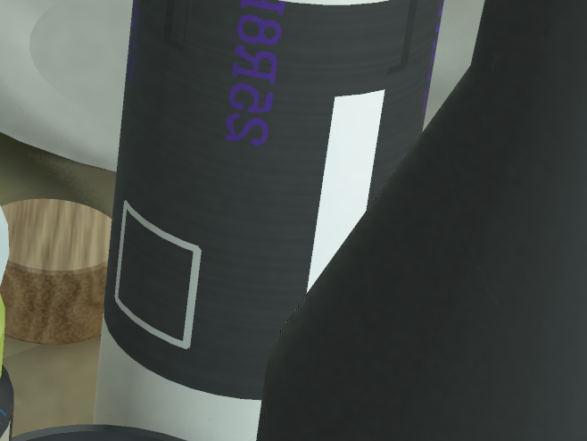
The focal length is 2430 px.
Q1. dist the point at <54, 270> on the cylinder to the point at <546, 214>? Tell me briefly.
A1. Roughly 15 inches in a straight line.

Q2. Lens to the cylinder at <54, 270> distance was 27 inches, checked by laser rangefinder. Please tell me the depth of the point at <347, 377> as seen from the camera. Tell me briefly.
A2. 13.1 inches from the camera.

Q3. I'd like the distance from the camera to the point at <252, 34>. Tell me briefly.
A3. It's 22.2 inches away.

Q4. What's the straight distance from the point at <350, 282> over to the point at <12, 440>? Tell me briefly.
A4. It comes to 11.1 inches.

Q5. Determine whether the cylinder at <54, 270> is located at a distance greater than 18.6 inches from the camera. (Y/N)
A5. Y

